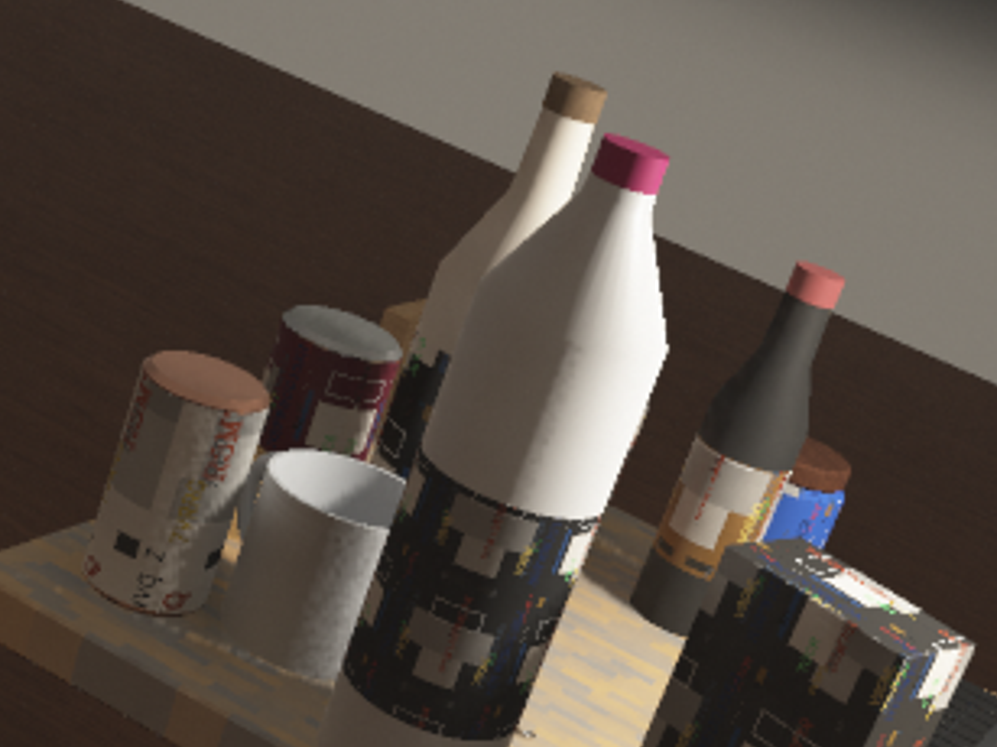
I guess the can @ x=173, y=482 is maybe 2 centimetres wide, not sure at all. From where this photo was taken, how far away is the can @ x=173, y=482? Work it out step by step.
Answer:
Real size: about 6.2 cm
Opposite edges: (113, 464), (234, 503)
Size in the image = sqrt((234 - 113)^2 + (503 - 464)^2) = 127 px
Focal length: about 2080 px
Distance = focal length * real size / size in the image = 2080 * 6.2 / 127 = 101.5 cm
